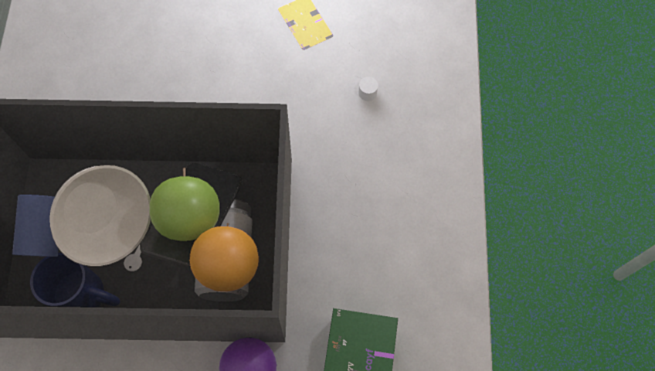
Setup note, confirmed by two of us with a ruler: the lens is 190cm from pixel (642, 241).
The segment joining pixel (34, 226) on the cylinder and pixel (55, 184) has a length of 18cm.
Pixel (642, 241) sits 190cm from the camera.
